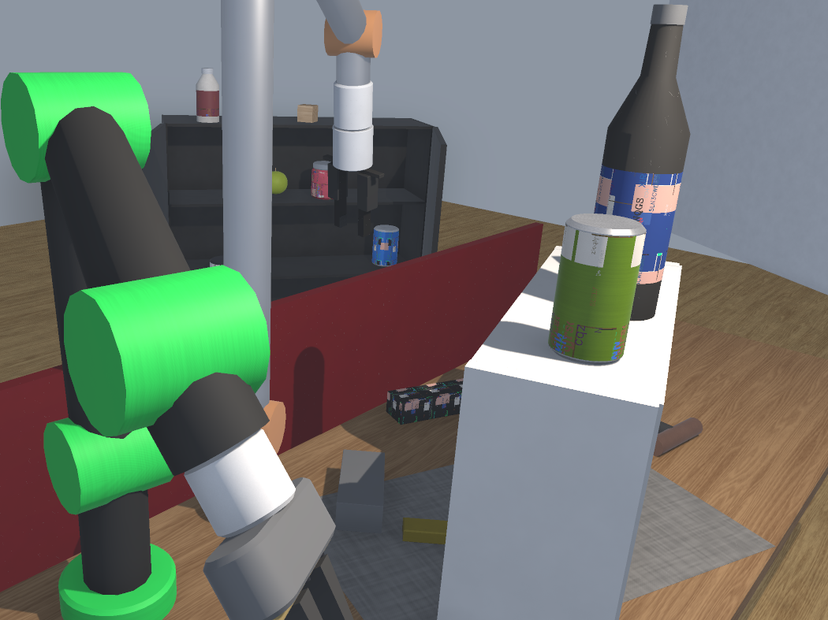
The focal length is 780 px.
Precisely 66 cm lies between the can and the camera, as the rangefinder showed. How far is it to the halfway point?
Going by the figure you gave, it's 33 cm.
